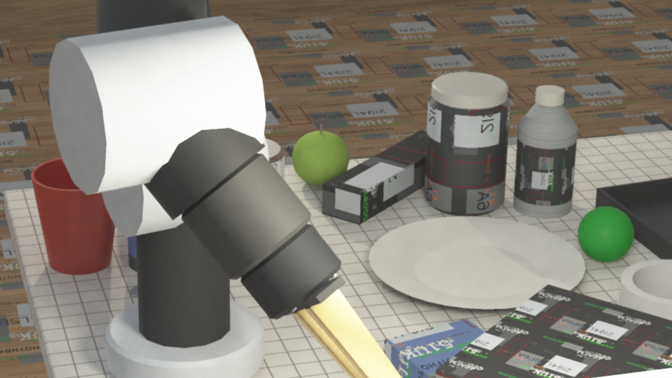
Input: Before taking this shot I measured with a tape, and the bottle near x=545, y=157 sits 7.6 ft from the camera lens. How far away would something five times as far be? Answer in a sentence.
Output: It works out to 38 ft.
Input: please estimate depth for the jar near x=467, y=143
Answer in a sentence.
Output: It's 7.6 ft away.
